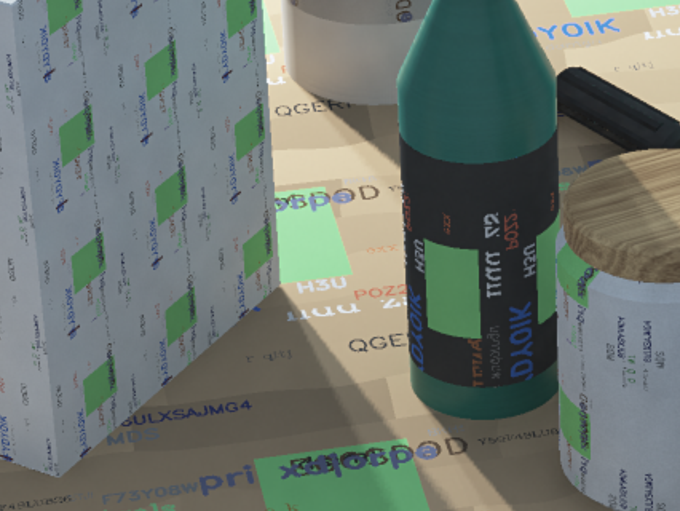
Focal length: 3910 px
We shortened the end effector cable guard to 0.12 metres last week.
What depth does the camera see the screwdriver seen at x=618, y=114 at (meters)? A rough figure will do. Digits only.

1.7

